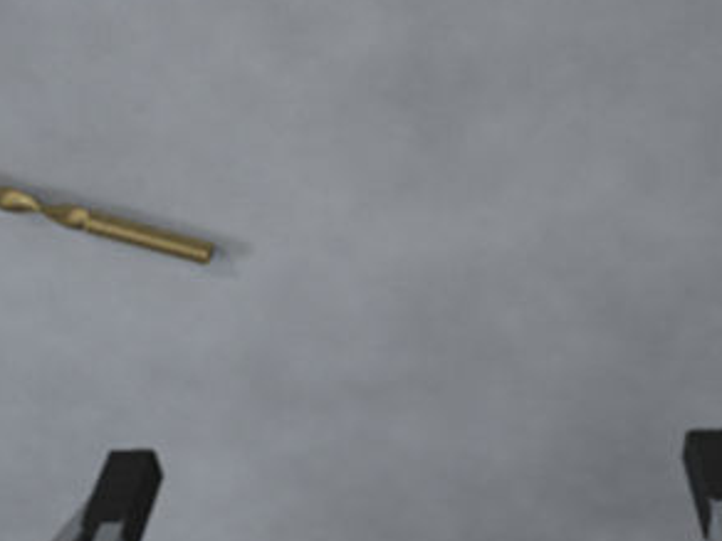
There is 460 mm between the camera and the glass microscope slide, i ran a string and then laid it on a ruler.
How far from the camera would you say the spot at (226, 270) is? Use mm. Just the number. 278
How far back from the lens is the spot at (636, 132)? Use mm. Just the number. 240
